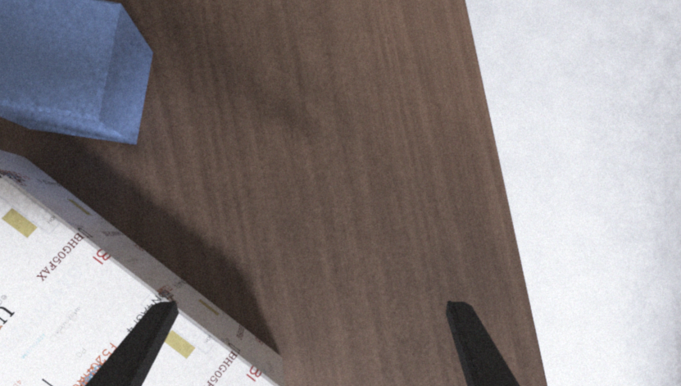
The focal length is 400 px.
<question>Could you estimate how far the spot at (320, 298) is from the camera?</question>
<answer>Relative to the camera, the spot at (320, 298) sits at a depth of 161 mm.</answer>
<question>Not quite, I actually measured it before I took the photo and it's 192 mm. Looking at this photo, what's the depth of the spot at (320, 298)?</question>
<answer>In camera coordinates, the spot at (320, 298) has a depth of 192 mm.</answer>
